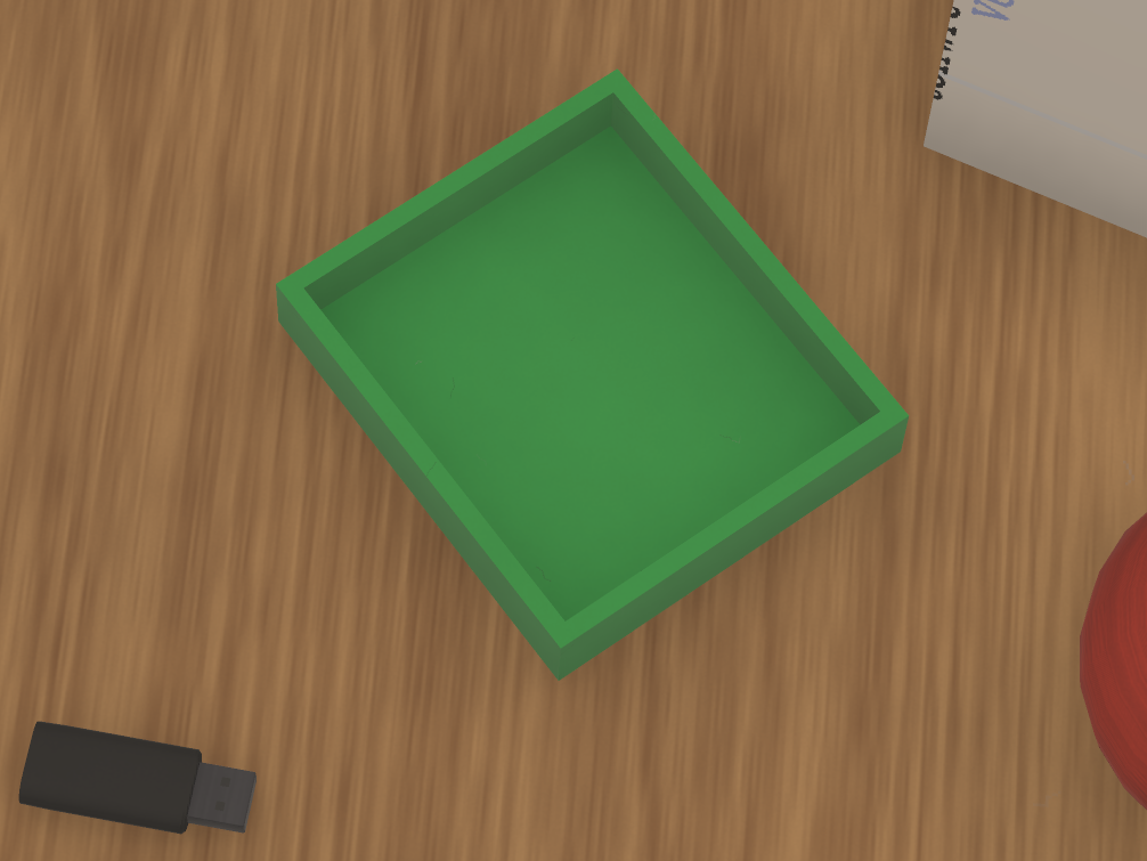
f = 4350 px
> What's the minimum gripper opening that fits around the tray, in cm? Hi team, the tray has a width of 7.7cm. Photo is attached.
7.7cm
